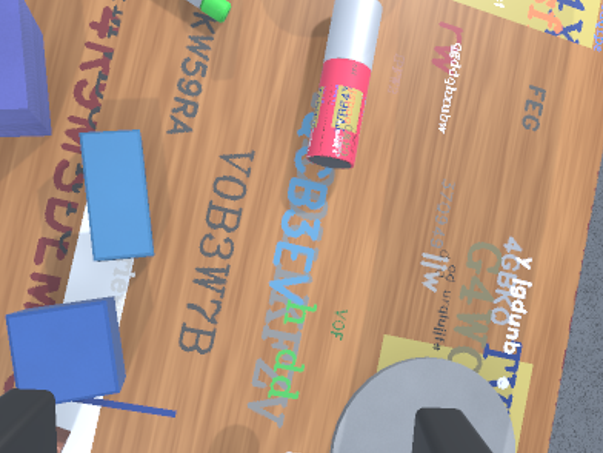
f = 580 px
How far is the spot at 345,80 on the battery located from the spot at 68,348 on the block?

I get 5.9 inches.

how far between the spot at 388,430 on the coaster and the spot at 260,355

It's about 2.6 inches.

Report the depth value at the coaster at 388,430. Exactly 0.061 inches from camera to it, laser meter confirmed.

About 10 inches, going by the photo. Is 0.061 inches a typo?

